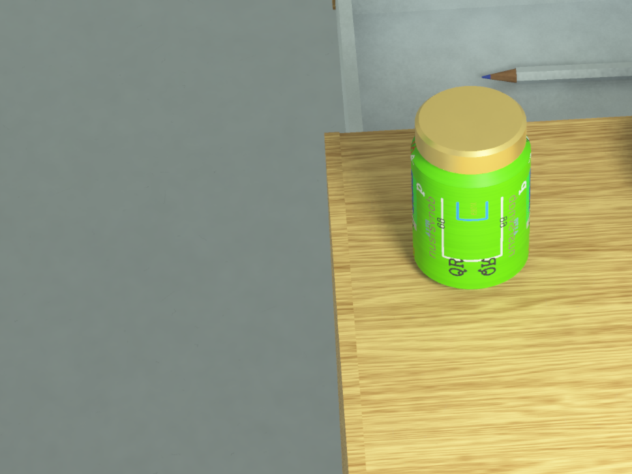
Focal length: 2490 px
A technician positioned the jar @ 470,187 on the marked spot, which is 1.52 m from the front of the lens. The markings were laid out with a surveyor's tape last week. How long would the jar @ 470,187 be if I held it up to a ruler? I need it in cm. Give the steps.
Depth ≈ 152.0 cm (given)
Endpoints: (470, 86), (470, 289)
Span in the image = 289 - 86 = 203 px
Actual span = depth · span in the image / focal length = 152.0 · 203 / 2490 = 12.4 cm
